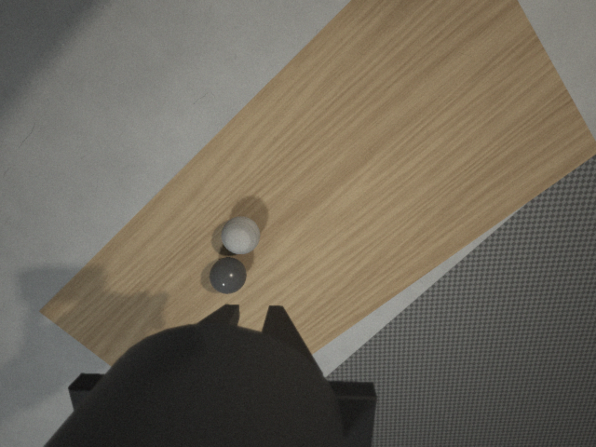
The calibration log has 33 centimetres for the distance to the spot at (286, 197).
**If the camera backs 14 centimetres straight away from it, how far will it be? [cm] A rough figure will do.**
That would be 47 centimetres.

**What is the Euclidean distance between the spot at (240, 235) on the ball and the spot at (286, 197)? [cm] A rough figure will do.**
I get 7 centimetres.

